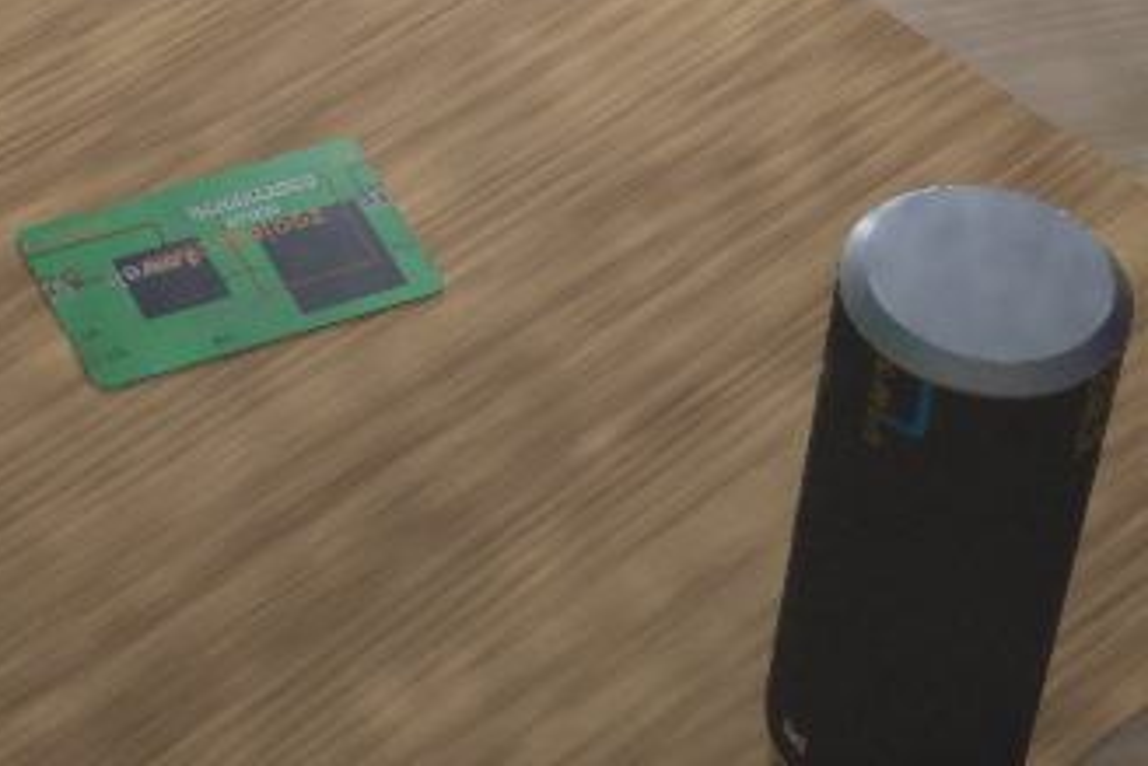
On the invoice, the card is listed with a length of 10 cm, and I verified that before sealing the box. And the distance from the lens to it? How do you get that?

Physical size ≈ 10.0 cm (from the question)
Edge pixels: (57, 311), (400, 213)
Size in the image = sqrt((400 - 57)^2 + (311 - 213)^2) = 357 px
Focal length ≈ 4030 px
Distance = focal length * physical size / size in the image = 4030 * 10.0 / 357 = 112.9 cm
